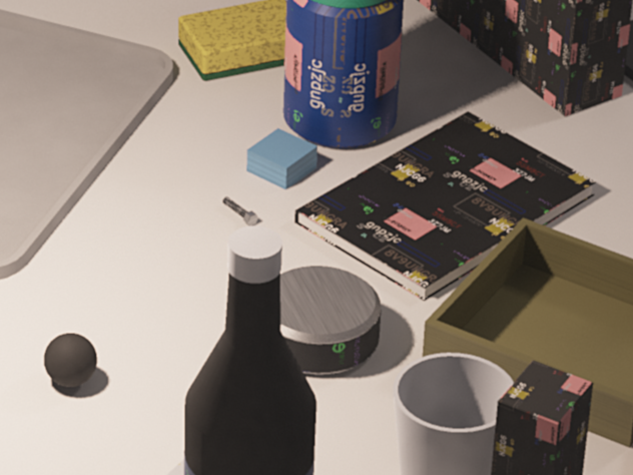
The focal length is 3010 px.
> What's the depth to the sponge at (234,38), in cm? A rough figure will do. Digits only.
233
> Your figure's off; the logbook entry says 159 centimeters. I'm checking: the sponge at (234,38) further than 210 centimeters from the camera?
No.
